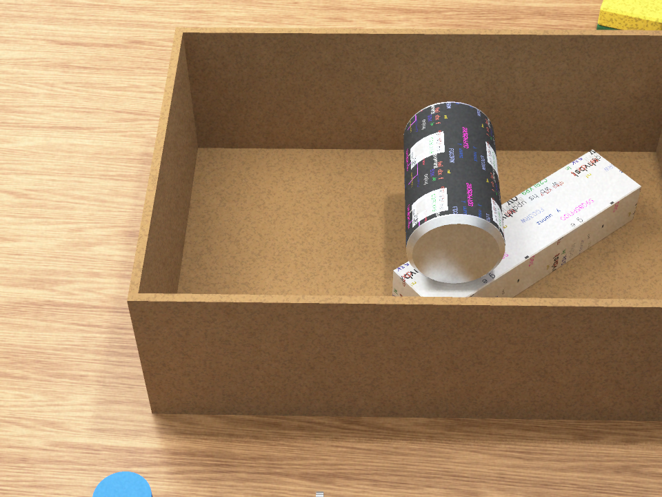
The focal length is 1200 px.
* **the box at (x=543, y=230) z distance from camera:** 855mm
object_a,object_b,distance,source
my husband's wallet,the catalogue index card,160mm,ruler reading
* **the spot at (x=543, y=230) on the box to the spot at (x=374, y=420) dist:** 186mm
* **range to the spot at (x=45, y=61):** 1049mm
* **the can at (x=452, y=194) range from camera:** 789mm
